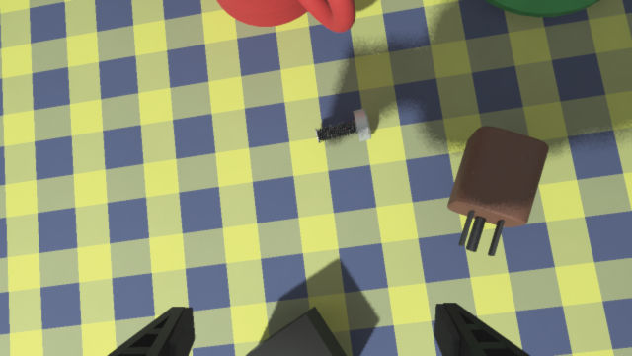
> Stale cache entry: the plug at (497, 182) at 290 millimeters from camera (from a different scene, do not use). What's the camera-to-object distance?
It's 202 millimeters away.
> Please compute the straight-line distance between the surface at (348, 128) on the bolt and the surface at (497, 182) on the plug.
Estimated: 74 millimeters.
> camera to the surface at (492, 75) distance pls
247 millimeters from the camera.
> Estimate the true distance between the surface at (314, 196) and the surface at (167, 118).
The distance is about 88 millimeters.
